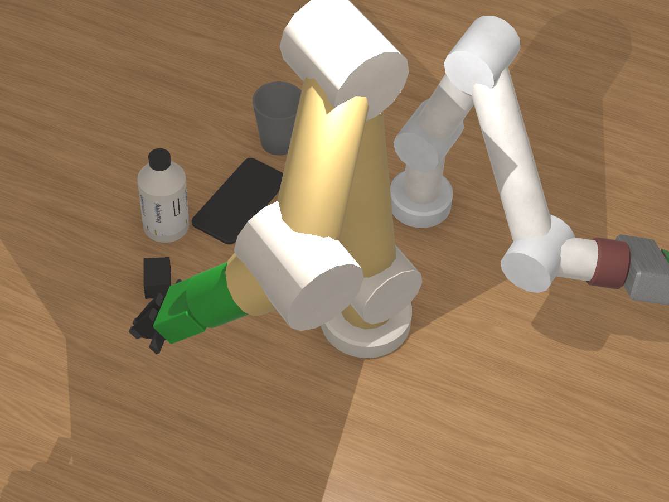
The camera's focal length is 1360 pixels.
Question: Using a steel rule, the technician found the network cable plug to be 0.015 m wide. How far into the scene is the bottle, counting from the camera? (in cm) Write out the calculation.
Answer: Physical span ≈ 6.4 cm
Endpoints: (139, 197), (186, 193)
Span in pixels = √((186 - 139)² + (197 - 193)²) = 47 px
Depth = focal length × physical span / span in pixels = 1360 × 6.4 / 47 = 185.2 cm
